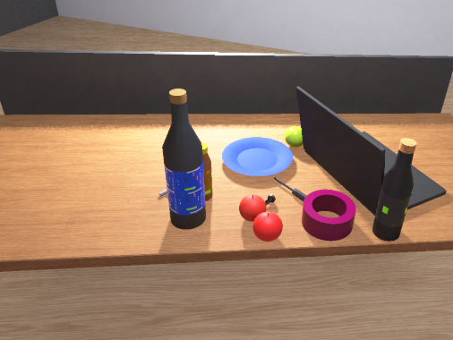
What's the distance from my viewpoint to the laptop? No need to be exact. 94 centimetres
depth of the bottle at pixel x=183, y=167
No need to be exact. 81 centimetres
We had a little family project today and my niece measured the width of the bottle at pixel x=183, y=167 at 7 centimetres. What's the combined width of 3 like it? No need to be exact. 21 centimetres
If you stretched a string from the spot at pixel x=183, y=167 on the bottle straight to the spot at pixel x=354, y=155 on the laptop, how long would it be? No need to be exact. 35 centimetres
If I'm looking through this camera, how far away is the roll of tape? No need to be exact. 84 centimetres
